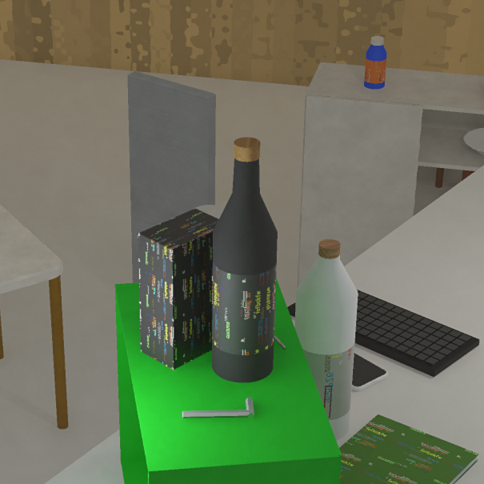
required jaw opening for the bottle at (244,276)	0.07 m.
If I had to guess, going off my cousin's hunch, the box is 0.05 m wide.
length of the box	0.19 m.
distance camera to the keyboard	2.46 m.
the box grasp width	0.09 m.
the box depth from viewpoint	1.8 m.
